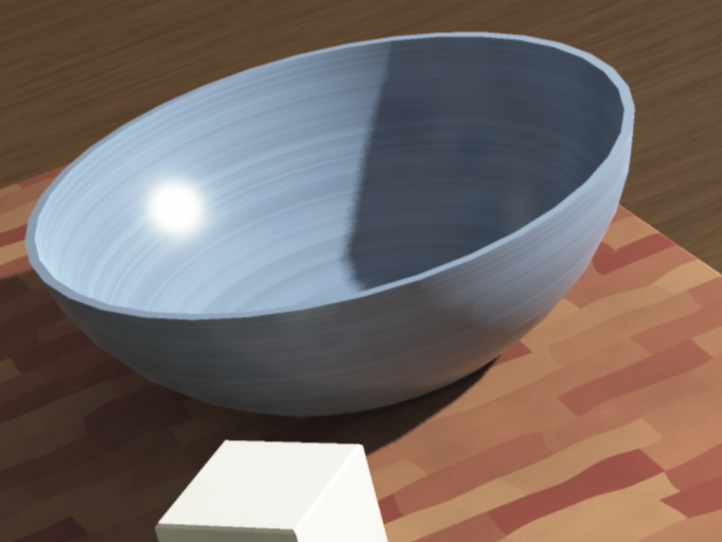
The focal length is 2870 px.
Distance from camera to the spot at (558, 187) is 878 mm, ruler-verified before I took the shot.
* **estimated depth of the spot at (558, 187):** 878 mm.
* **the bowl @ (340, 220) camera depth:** 916 mm.
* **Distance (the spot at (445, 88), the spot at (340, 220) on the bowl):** 53 mm.
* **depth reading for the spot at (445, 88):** 913 mm.
